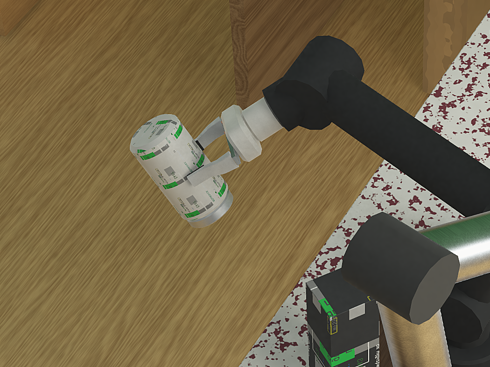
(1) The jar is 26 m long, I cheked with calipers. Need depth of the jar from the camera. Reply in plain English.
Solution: 2.76 m, roughly.
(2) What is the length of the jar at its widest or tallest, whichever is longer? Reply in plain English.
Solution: About 0.16 m, going by the photo. Is 26 m a typo?
